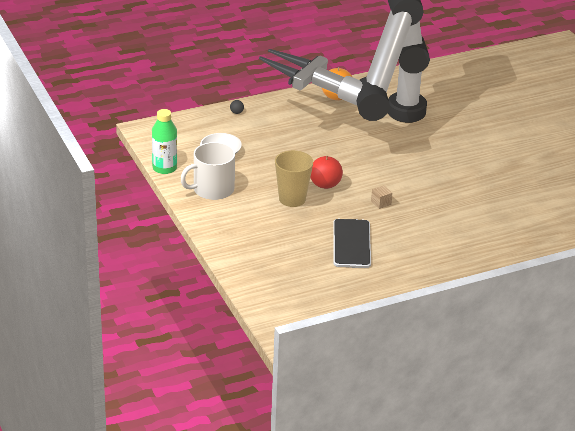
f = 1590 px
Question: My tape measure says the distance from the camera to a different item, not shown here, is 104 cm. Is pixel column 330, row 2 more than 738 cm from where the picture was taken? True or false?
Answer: False

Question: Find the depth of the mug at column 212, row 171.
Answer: 333 cm

